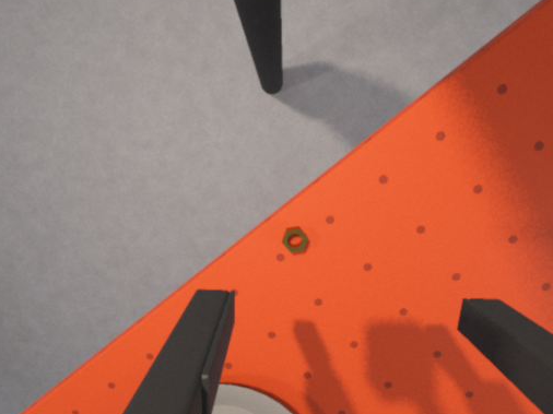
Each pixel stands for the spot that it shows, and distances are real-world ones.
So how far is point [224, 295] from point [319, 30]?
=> Straight line: 122.2 cm.
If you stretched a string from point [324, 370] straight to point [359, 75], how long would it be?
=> Close to 110.8 cm.
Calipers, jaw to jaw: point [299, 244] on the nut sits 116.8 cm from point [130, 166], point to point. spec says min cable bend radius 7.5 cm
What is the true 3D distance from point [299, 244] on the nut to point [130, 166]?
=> I get 116.8 cm.
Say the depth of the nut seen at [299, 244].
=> 23.5 cm.
